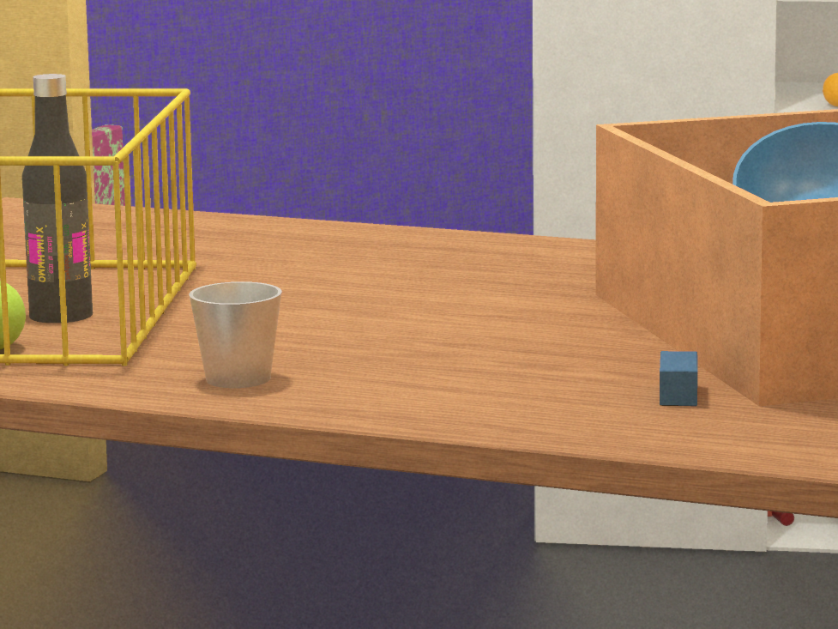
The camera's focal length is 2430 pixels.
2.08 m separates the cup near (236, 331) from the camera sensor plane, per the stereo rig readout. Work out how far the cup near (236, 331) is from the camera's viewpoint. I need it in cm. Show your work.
Distance = 208.0 cm, as given
Answer: 208.0 cm
